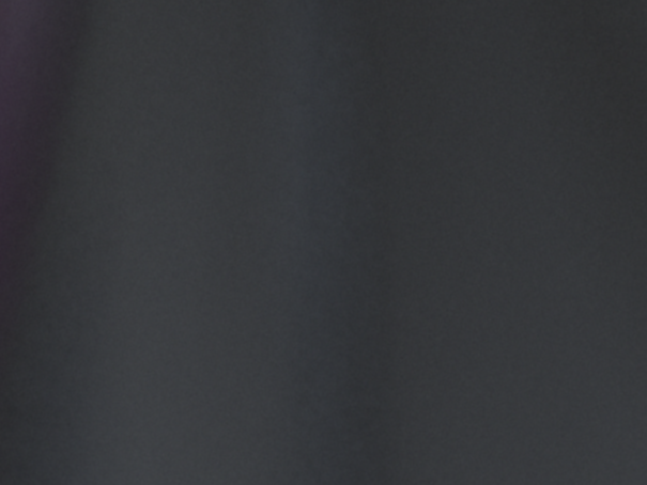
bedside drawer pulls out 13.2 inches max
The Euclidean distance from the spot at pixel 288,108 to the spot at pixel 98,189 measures 0.6 inches.
